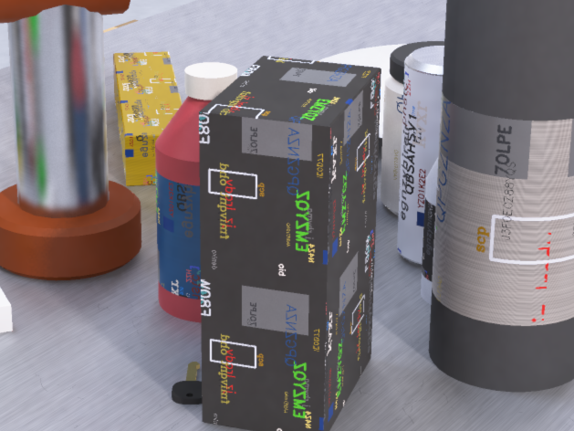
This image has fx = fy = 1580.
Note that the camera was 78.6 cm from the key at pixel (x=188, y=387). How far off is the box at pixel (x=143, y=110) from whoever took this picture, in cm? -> 108 cm
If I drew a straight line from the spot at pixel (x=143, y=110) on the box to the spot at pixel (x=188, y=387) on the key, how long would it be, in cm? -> 33.7 cm
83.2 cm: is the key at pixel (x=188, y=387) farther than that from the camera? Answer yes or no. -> No
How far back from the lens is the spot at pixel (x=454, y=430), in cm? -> 75.7 cm
